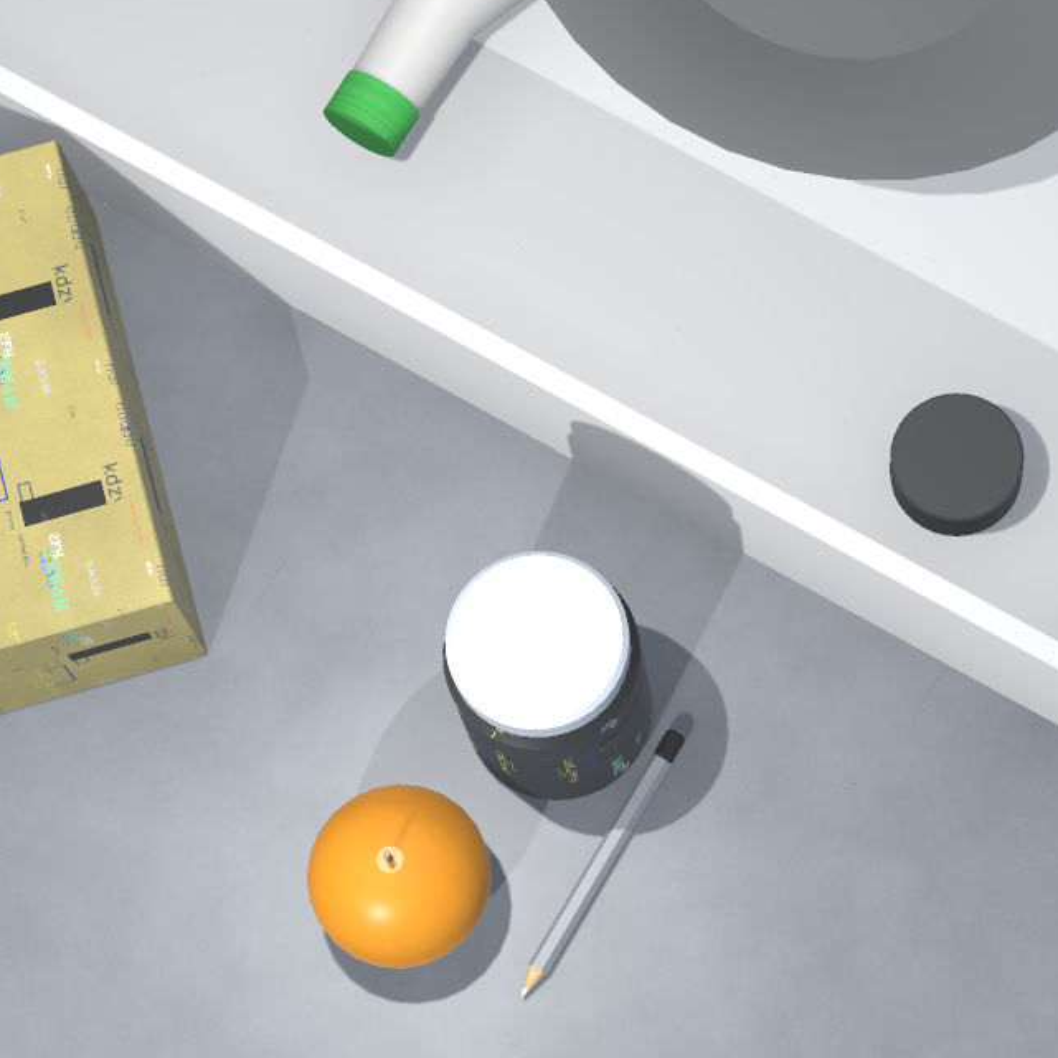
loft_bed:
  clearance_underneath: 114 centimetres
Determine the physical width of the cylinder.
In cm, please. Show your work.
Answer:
Distance ≈ 145.2 cm
Edge pixels: (890, 464), (1022, 464)
Size in pixels = 1022 - 890 = 132 px
Focal length ≈ 4090 px
True size = distance × size in pixels / focal length = 145.2 × 132 / 4090 = 4.7 cm
